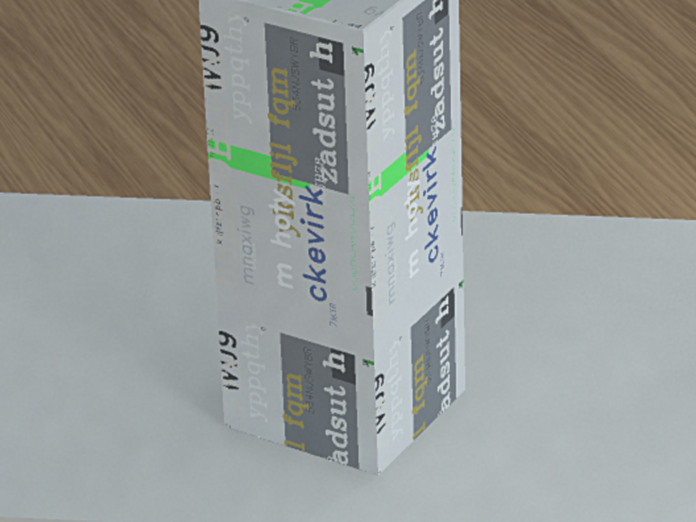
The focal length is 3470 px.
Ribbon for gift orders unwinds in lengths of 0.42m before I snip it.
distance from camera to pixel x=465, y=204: 2.17m
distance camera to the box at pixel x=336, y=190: 1.32m
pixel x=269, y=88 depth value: 1.31m
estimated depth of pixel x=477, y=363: 1.44m
